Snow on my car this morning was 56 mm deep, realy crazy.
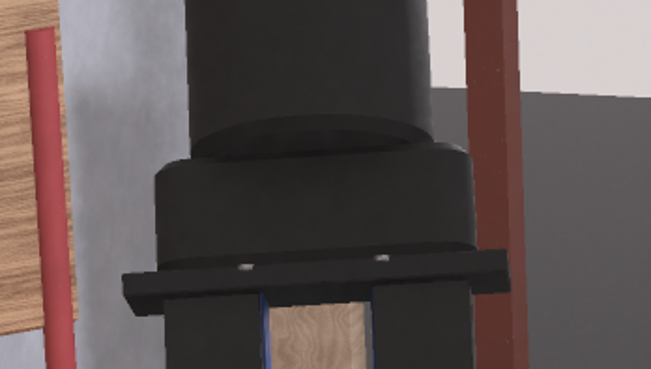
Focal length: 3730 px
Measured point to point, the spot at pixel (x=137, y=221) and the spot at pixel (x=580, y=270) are 1502 mm apart.
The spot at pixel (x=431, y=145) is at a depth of 931 mm.
